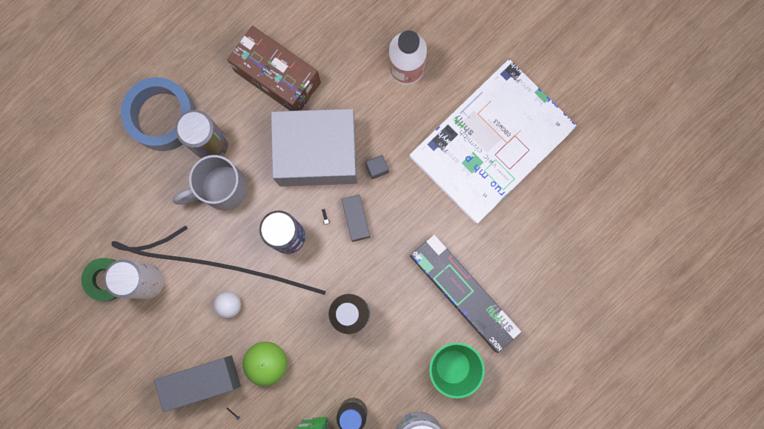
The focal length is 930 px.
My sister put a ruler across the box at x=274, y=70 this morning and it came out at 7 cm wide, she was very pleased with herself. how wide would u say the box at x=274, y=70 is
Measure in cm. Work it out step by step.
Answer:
Actual size ~ 7.0 cm (from the question)
There's nothing to calculate: the width is 7.0 cm.
